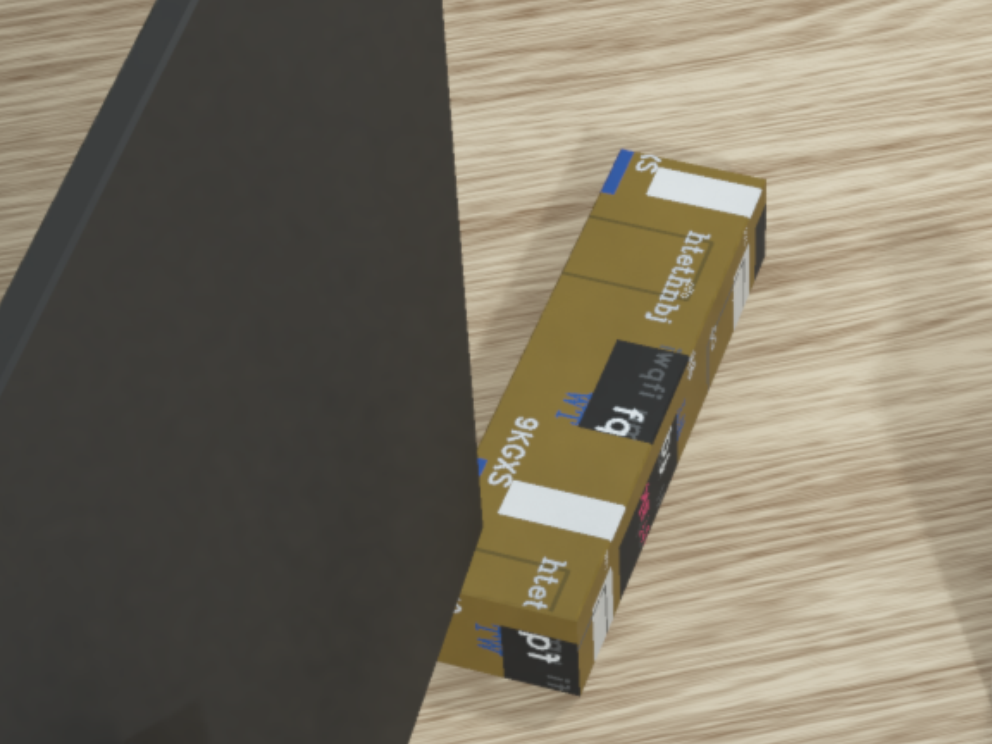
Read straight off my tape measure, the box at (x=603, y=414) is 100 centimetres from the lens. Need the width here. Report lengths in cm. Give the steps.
Distance ≈ 100.0 cm (given)
Edge pixels: (510, 382), (680, 453)
Span in the image = sqrt((680 - 510)^2 + (453 - 382)^2) = 184 px
Focal length ≈ 3280 px
Actual span = distance * span in the image / focal length = 100.0 * 184 / 3280 = 5.6 cm
